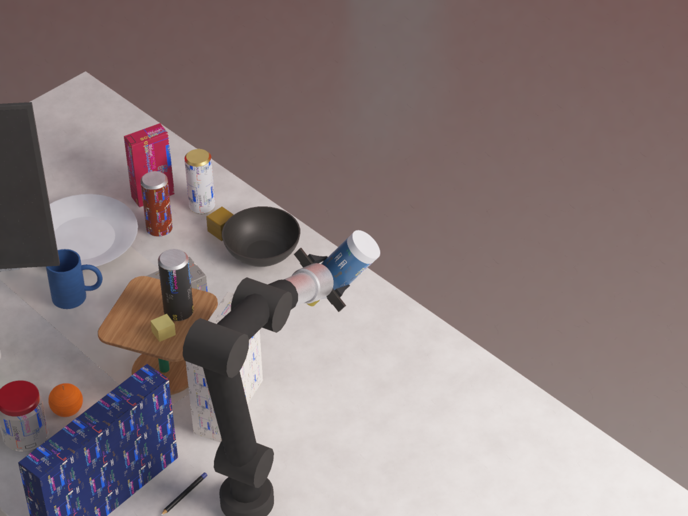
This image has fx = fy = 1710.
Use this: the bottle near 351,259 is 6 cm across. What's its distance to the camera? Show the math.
Physical span = 6.0 cm (as stated)
Edge pixels: (337, 247), (361, 272)
Span in the image = sqrt((361 - 337)**2 + (272 - 247)**2) = 35 px
Distance from the camera = focal length * physical span / span in the image = 1710 * 6.0 / 35 = 293.1 cm
